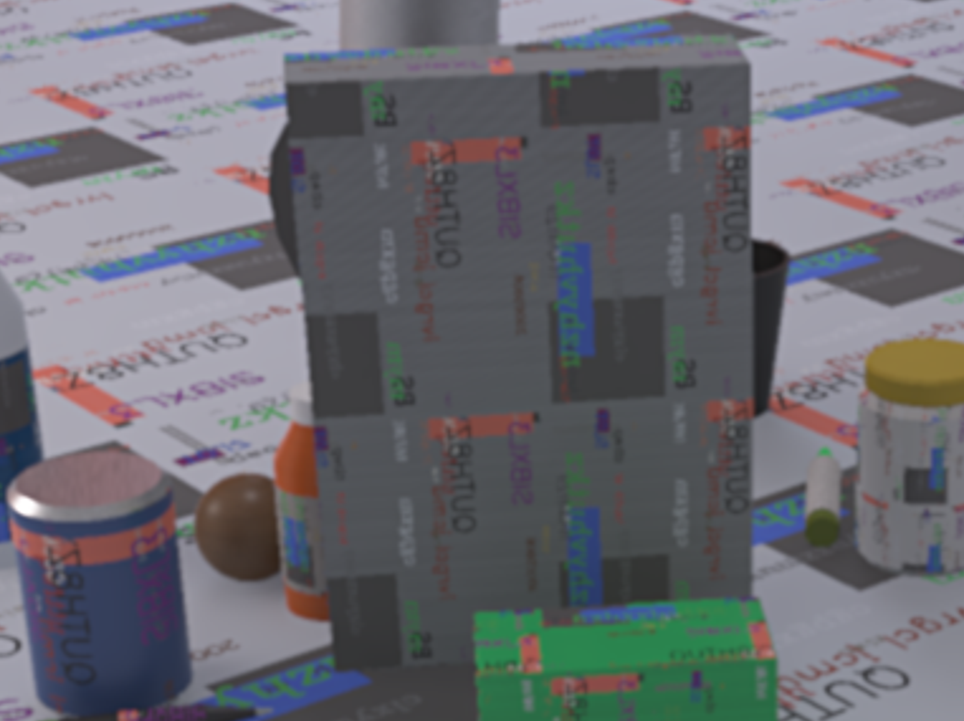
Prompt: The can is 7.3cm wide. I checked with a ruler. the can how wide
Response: 7.3cm

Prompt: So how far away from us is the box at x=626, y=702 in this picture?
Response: Approximately 114.8cm

